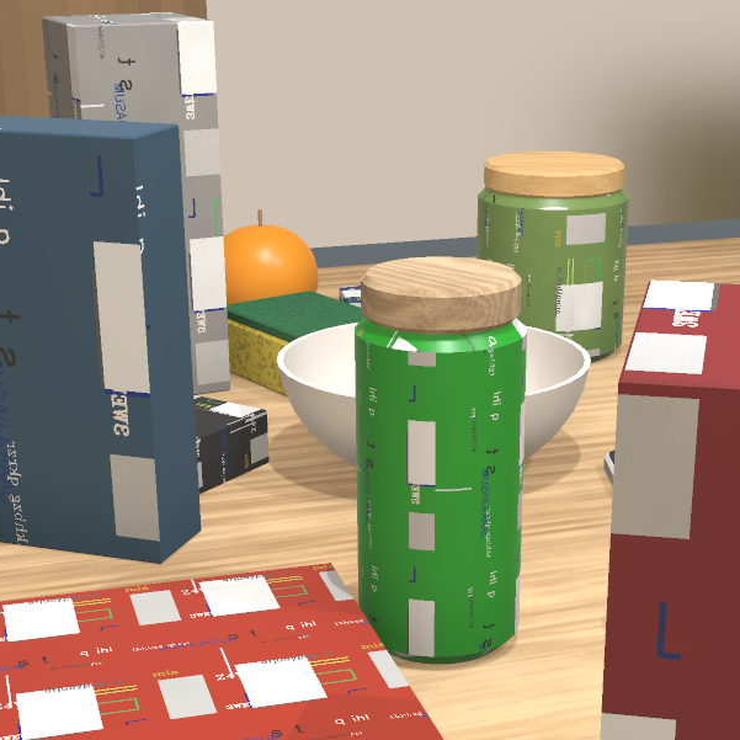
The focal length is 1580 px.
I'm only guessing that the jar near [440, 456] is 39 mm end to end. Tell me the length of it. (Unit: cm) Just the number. 14.4
